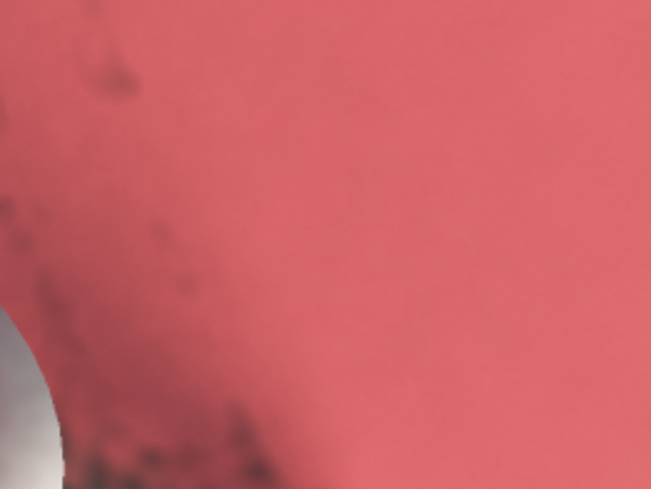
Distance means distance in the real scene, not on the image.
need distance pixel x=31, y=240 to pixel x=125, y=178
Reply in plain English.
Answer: In the real scene, pixel x=31, y=240 and pixel x=125, y=178 are separated by 1.6 cm, point to point.
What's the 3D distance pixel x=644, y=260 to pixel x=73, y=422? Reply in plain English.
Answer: Taking depth into account, pixel x=644, y=260 and pixel x=73, y=422 are 7.9 cm apart.
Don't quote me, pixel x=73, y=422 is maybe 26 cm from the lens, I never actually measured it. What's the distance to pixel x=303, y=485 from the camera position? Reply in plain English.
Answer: Along the camera's viewing axis, pixel x=303, y=485 is 12.5 cm out.
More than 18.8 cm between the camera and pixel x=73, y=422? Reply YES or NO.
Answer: NO.
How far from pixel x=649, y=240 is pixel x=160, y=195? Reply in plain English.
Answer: Straight-line distance, pixel x=160, y=195 to pixel x=649, y=240: 6.1 cm.
